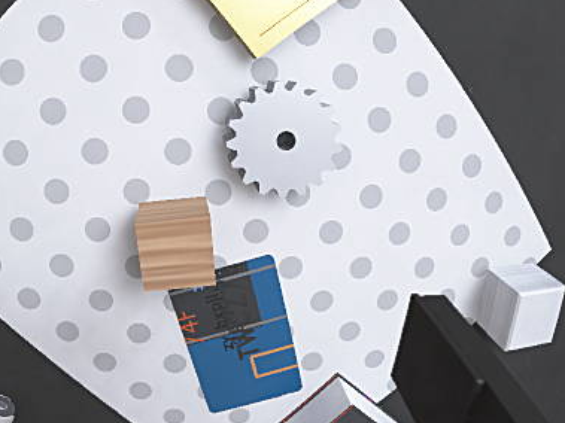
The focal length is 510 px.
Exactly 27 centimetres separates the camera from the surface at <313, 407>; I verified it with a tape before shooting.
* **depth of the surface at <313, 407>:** 27 centimetres
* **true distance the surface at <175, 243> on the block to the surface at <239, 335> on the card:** 8 centimetres
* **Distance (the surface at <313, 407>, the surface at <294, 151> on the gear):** 15 centimetres
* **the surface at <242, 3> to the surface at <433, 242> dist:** 15 centimetres
